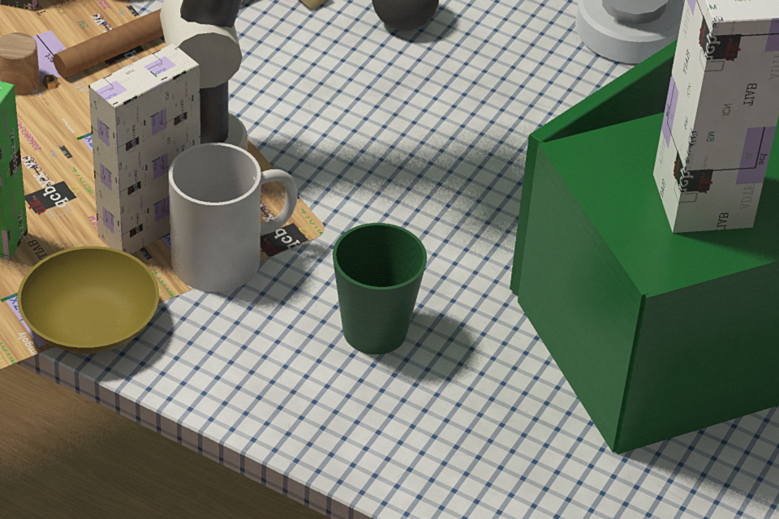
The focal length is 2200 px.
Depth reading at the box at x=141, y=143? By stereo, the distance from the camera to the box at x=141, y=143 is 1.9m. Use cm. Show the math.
Depth = 190.0 cm (your figure)
Answer: 190.0 cm
